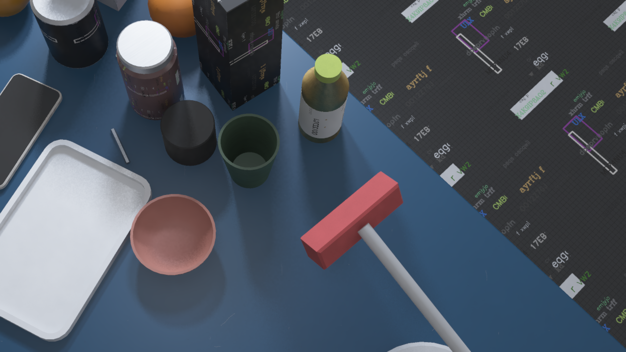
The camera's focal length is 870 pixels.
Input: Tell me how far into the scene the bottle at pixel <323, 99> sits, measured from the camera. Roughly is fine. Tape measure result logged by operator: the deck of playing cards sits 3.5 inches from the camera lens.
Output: About 39 inches
